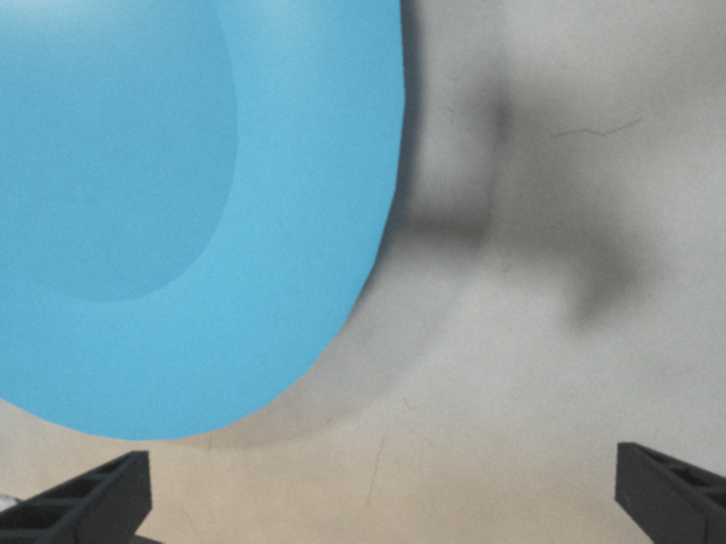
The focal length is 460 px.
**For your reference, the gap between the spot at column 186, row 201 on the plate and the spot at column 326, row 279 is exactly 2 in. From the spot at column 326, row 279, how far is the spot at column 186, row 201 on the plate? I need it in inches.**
2

